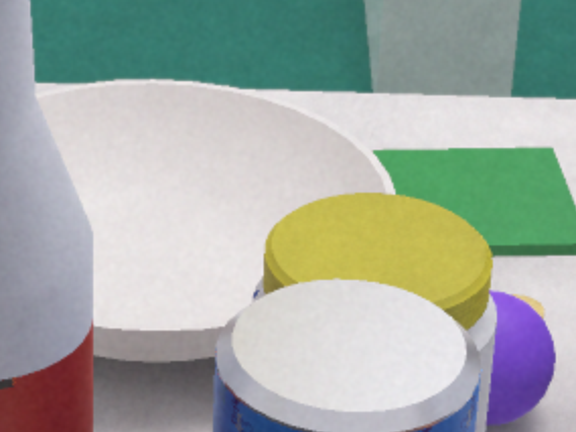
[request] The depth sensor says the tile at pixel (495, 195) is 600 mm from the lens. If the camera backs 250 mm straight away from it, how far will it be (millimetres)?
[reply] 850 mm
